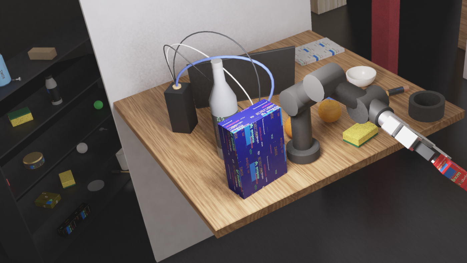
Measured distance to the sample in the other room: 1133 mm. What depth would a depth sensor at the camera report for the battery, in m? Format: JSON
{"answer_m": 1.79}
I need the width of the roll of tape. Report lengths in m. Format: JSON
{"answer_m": 0.1}
